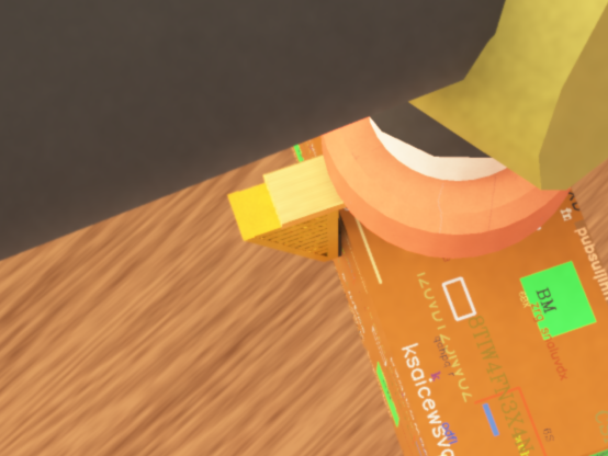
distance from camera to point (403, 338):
56.5 centimeters.
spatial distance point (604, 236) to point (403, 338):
132.3 centimeters.
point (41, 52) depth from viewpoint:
26.3 centimeters.
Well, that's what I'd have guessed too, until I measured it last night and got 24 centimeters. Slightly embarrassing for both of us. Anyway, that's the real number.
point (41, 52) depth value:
24 centimeters.
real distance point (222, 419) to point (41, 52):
137.8 centimeters.
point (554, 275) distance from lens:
52.1 centimeters.
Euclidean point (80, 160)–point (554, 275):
28.9 centimeters.
